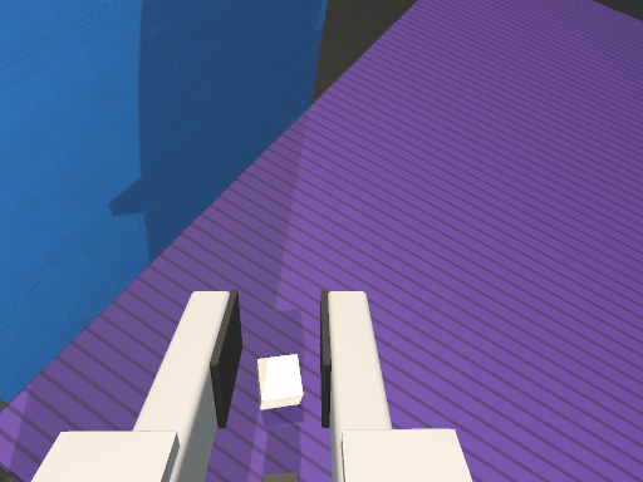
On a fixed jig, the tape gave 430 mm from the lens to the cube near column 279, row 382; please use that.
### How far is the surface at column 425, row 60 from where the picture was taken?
~832 mm

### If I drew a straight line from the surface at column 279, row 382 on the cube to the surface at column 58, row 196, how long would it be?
~679 mm

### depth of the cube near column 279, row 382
430 mm

